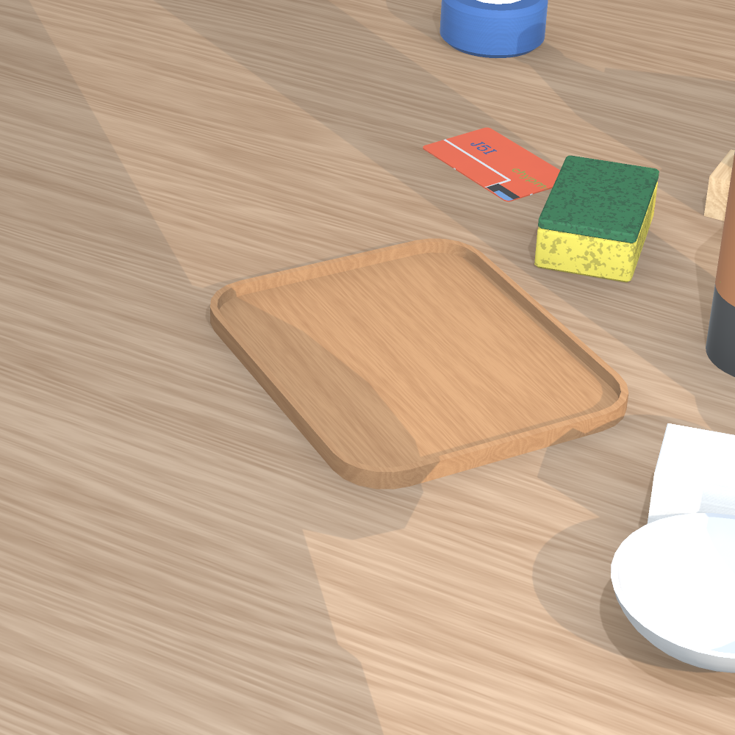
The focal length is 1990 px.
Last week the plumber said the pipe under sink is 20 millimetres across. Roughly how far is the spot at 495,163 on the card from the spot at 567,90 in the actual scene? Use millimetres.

124 millimetres.

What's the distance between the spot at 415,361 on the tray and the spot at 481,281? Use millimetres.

93 millimetres.

